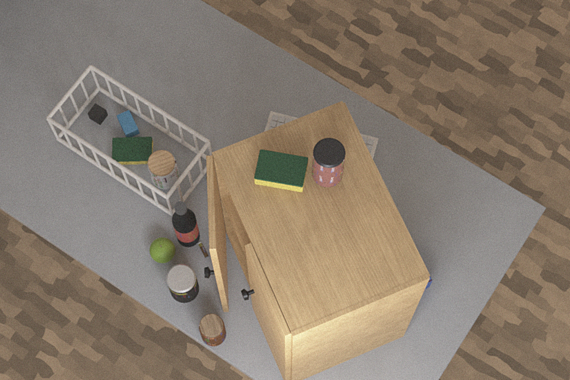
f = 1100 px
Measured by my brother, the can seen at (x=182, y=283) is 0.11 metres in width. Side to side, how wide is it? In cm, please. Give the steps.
Actual size ~ 11.0 cm (from the question)
Answer: 11.0 cm
